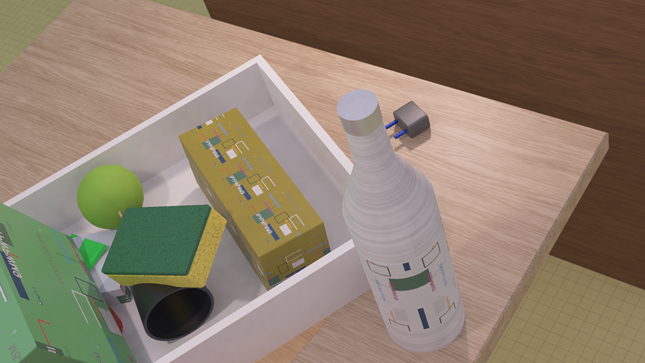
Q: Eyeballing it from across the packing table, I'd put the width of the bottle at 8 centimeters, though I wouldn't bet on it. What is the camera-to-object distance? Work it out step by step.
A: True span ~ 7.3 cm
Endpoints: (349, 232), (438, 209)
Span in the image = sqrt((438 - 349)**2 + (232 - 209)**2) = 92 px
Focal length ~ 930 px
Depth = focal length * true span / span in the image = 930 * 7.3 / 92 = 73.8 cm
